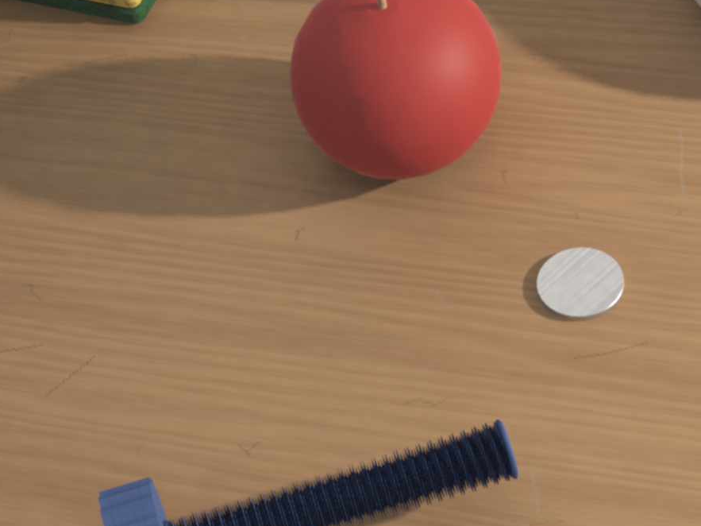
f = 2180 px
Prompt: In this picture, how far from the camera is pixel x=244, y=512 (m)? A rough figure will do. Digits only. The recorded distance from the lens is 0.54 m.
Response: 0.54

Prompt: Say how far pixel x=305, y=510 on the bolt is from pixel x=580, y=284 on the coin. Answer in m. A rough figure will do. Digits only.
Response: 0.11

